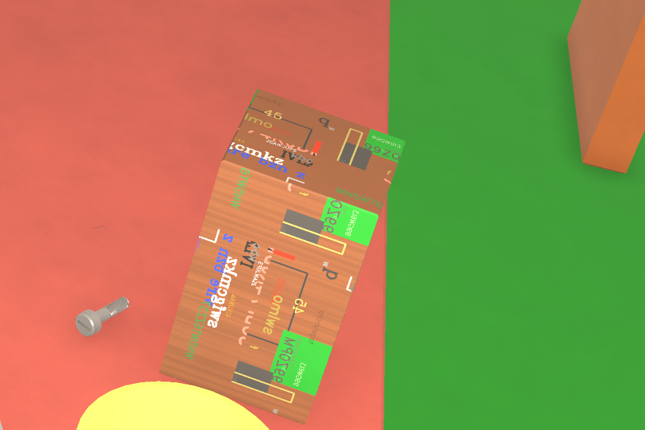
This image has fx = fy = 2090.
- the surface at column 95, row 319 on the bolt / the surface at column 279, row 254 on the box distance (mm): 104
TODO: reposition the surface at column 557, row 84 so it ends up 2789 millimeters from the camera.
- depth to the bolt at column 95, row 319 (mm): 954
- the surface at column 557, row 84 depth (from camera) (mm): 3000
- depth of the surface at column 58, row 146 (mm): 1073
